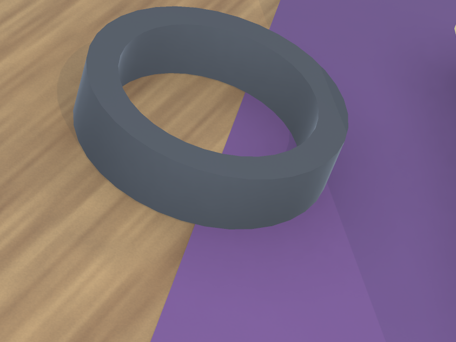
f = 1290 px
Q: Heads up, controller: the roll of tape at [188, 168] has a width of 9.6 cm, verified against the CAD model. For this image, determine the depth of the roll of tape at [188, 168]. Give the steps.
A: Physical size ~ 9.6 cm (your figure)
Endpoints: (79, 84), (339, 153)
Size in pixels = sqrt((339 - 79)**2 + (153 - 84)**2) = 269 px
Distance from the camera = focal length * physical size / size in pixels = 1290 * 9.6 / 269 = 46.0 cm
